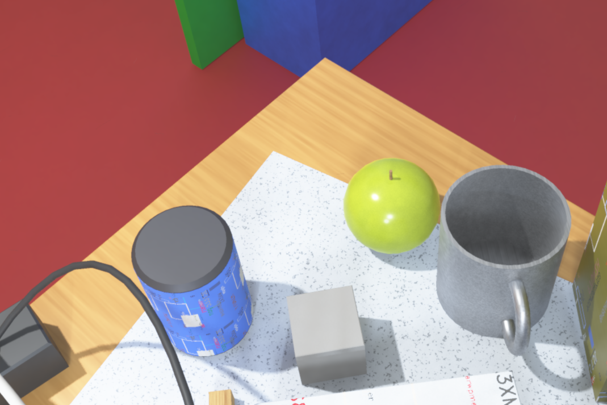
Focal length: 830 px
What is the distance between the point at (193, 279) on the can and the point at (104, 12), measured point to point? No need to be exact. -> 62 inches
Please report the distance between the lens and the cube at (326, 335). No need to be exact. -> 24 inches
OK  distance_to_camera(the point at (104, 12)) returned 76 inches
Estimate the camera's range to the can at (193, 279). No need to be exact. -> 22 inches
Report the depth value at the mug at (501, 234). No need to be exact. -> 26 inches
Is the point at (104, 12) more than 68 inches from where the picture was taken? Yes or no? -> Yes
